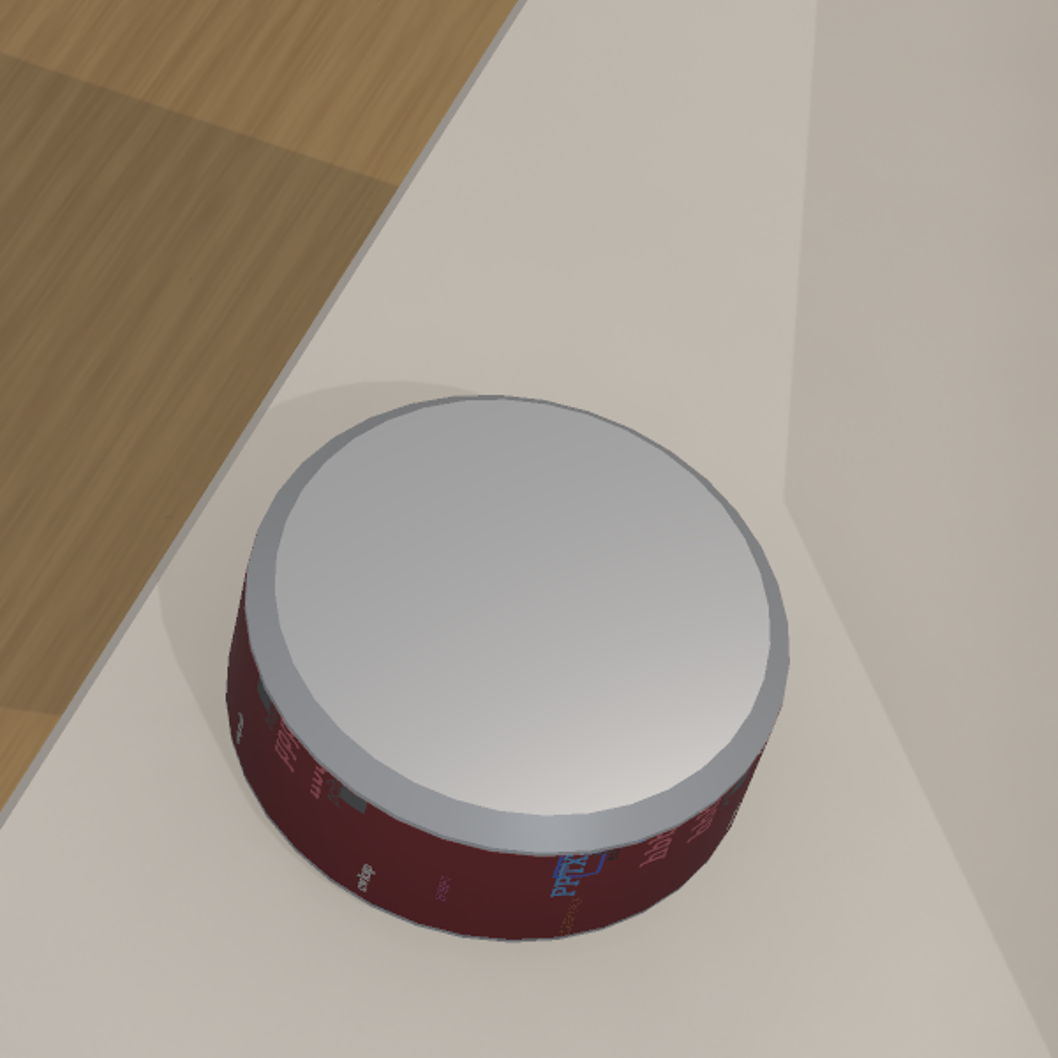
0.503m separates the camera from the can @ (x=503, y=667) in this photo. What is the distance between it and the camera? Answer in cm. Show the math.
Depth = 50.3 cm (from the question)
So the depth is 50.3 cm.
